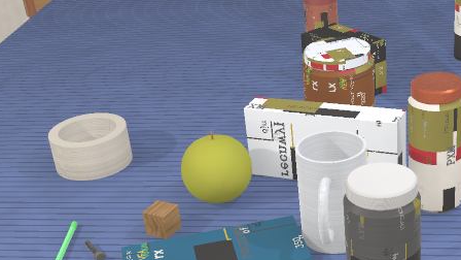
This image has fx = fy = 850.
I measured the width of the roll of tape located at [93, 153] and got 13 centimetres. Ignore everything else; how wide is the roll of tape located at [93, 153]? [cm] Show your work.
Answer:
Physical size = 13.0 cm, as given
There's nothing to calculate: the width is 13.0 cm.
